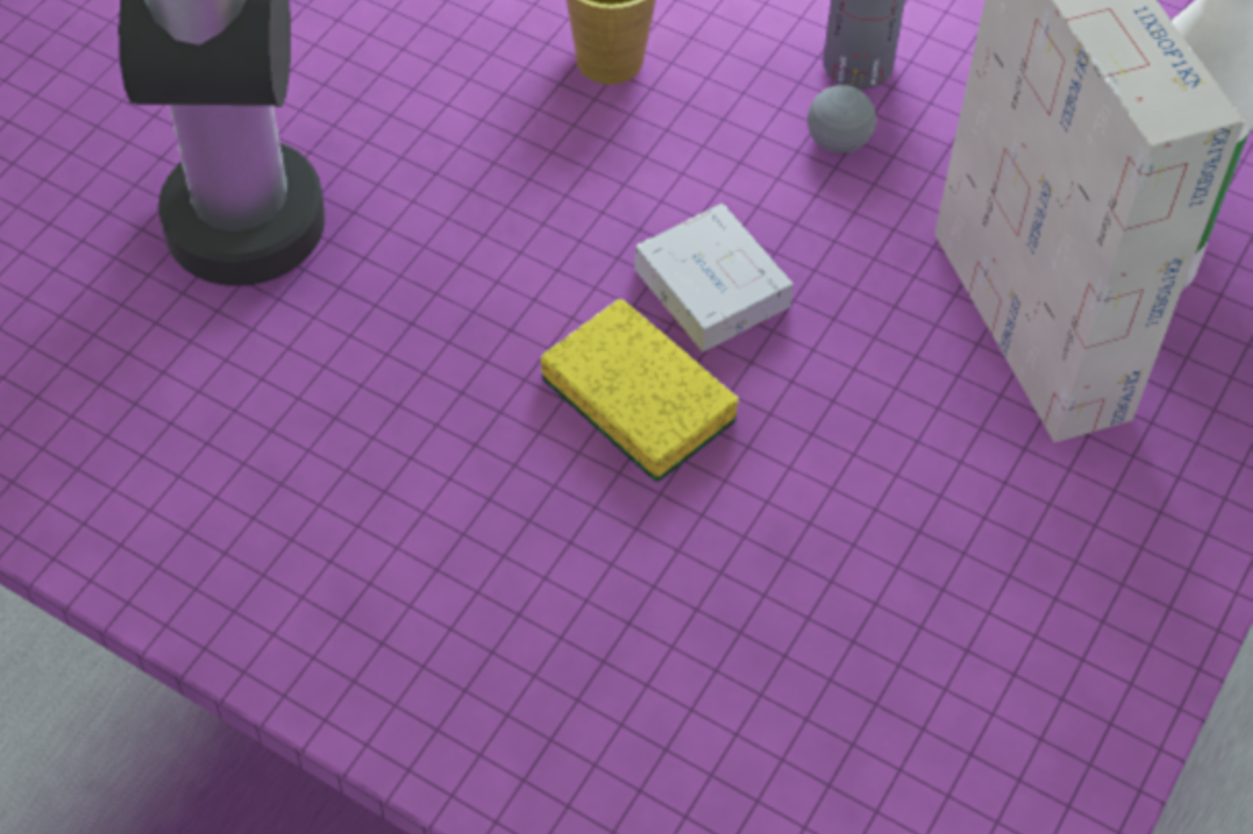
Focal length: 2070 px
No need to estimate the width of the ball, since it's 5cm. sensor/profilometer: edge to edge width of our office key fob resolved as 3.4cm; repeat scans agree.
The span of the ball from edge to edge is 5cm.
